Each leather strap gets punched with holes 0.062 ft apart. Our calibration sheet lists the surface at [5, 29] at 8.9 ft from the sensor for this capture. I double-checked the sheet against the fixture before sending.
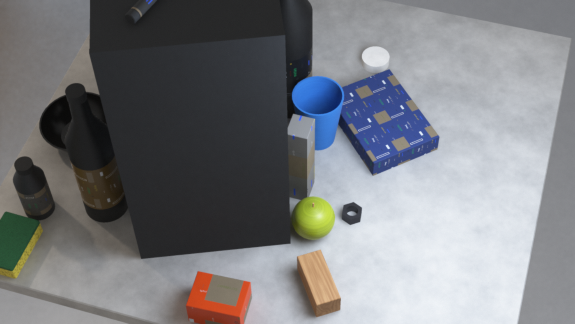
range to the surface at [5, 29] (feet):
8.9
